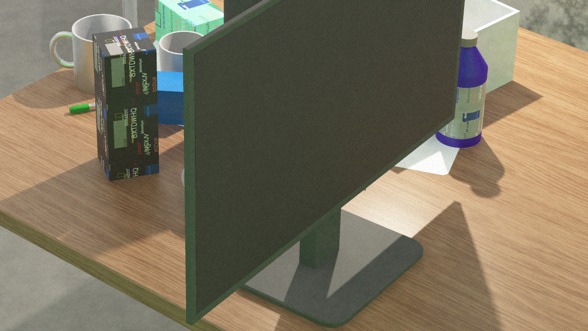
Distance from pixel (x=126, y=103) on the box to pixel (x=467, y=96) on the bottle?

It's about 1.6 ft.

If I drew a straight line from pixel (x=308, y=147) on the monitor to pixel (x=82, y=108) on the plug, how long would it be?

They're about 1.9 ft apart.

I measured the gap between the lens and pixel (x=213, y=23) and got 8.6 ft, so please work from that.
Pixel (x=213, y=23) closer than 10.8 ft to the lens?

Yes.

